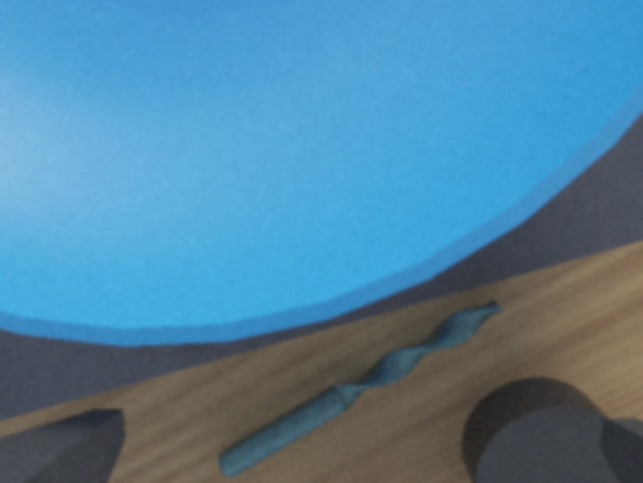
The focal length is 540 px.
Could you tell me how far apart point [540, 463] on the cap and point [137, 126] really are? My estimate is 11.8 centimeters.
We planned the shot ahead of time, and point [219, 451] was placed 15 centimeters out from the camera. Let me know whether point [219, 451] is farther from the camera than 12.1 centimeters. Yes.
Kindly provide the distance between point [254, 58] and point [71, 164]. It comes to 4.6 centimeters.
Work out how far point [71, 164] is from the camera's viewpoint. The depth is 11.4 centimeters.
